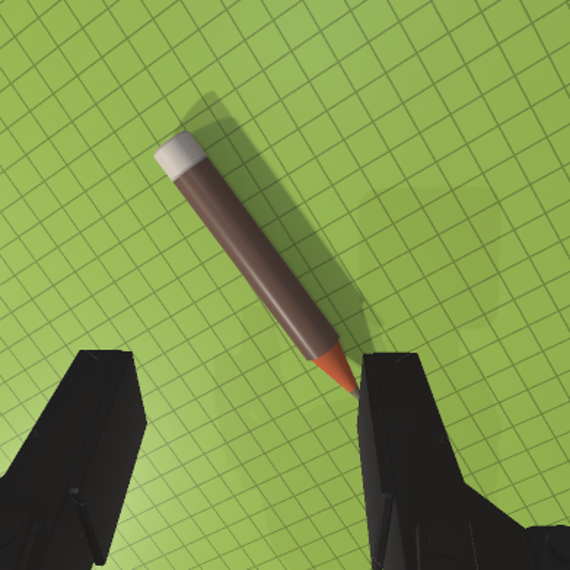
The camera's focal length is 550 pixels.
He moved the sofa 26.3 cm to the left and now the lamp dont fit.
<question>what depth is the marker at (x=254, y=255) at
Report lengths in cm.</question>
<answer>21.7 cm</answer>
